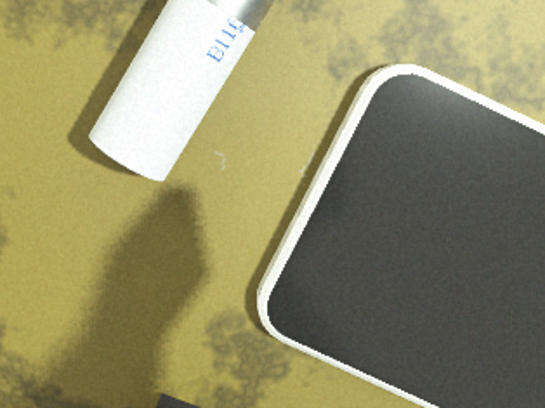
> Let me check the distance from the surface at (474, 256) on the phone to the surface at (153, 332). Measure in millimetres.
~83mm
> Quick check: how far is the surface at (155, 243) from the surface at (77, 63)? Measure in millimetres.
~50mm
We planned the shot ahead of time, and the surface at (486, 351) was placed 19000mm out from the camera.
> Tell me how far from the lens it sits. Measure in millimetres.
19000mm can't be right. It looks like about 200mm.
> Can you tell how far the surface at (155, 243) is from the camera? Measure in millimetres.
~194mm
